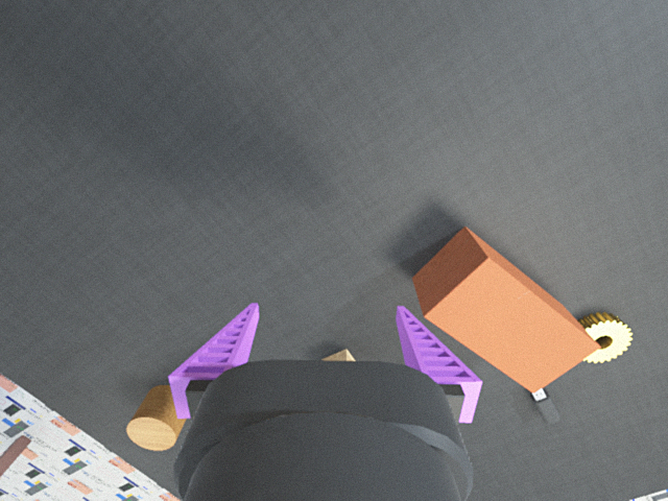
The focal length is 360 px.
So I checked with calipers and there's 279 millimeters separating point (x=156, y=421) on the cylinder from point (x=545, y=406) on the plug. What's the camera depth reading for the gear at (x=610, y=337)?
237 millimeters.
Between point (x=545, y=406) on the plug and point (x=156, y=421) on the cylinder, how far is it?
279 millimeters.
